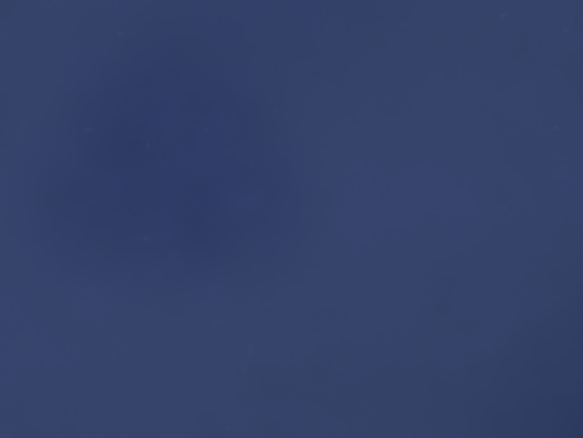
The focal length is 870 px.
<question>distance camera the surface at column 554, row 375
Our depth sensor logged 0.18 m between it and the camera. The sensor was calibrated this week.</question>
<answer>0.18 m</answer>
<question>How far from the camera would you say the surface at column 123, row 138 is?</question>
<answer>approx. 0.159 m</answer>
